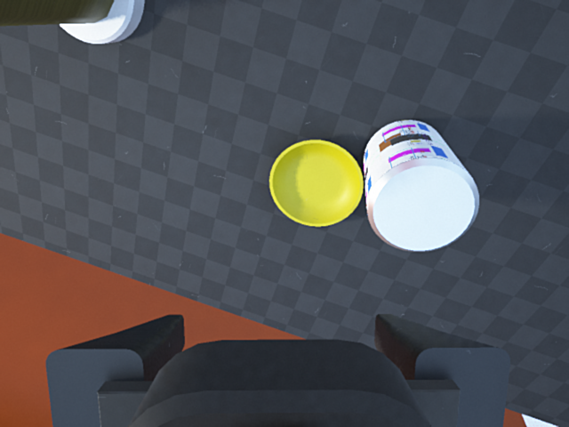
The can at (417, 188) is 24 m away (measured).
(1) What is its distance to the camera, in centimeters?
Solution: That 24 m doesn't fit this picture. I'd estimate 23.7 cm.
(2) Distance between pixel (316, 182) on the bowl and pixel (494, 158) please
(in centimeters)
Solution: Close to 16.7 cm.
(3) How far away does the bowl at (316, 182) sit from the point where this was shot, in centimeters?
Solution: 36.2 cm, roughly.
